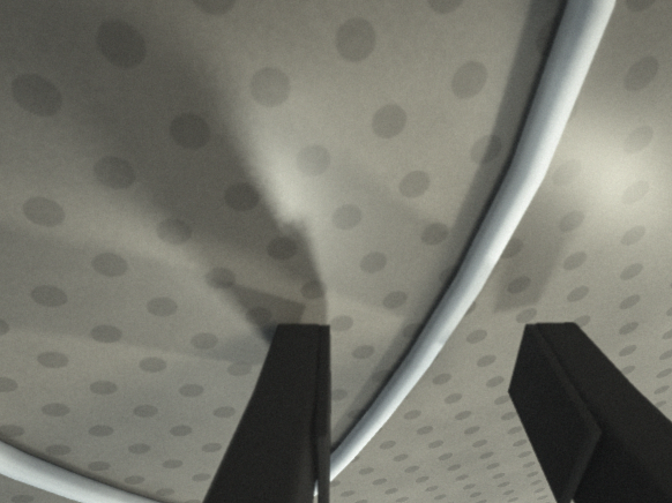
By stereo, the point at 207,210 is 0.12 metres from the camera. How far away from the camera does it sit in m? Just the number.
0.12
